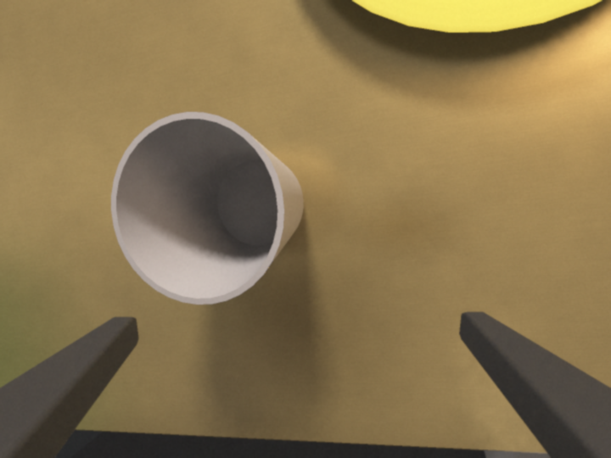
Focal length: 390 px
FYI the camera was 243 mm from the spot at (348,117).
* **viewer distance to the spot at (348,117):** 243 mm
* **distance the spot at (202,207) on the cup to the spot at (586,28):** 242 mm
